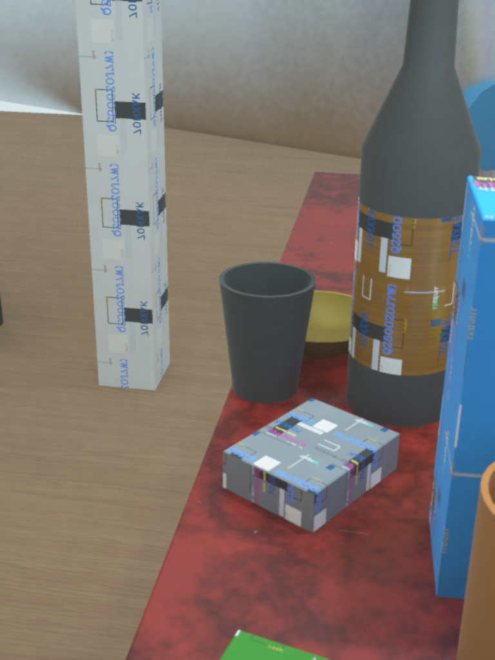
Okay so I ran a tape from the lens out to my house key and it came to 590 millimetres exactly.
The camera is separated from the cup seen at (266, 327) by 640 millimetres.
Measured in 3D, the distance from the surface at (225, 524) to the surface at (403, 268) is 197 millimetres.
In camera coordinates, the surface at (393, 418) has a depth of 644 millimetres.
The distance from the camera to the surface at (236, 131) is 4636 millimetres.
